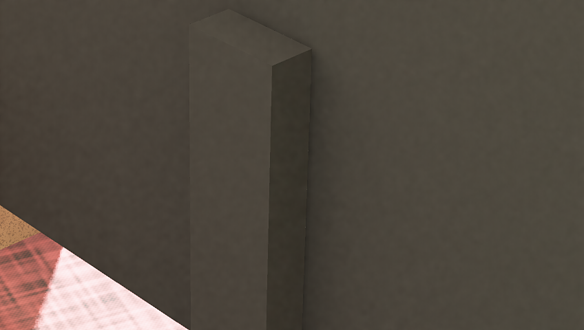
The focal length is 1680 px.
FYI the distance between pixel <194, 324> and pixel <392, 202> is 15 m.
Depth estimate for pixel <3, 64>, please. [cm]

96 cm

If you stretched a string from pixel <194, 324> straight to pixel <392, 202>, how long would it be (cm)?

I think there's been a mix-up: it looks like 15 cm, not 15 m.

